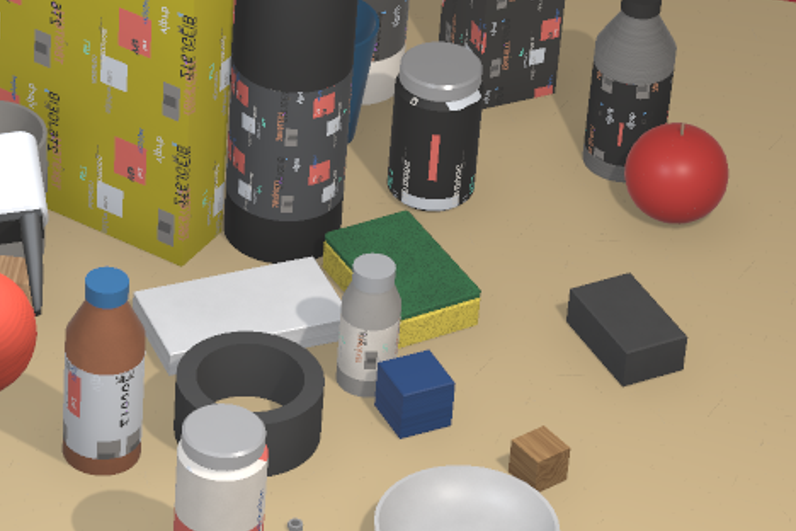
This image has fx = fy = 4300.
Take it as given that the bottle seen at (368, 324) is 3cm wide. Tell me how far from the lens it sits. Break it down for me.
Physical size = 3.0 cm (as stated)
Edges: (341, 323), (399, 328)
Apparent size = sqrt((399 - 341)^2 + (328 - 323)^2) = 58 px
Distance = focal length * physical size / apparent size = 4300 * 3.0 / 58 = 222.4 cm
